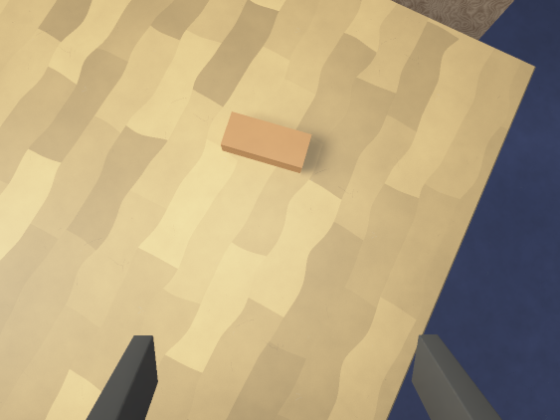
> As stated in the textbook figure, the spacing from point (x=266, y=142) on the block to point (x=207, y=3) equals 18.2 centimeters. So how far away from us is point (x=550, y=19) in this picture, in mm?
1432 millimetres from the camera.
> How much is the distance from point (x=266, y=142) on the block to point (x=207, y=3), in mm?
It comes to 182 millimetres.
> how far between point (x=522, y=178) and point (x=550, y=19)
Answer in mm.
It comes to 625 millimetres.
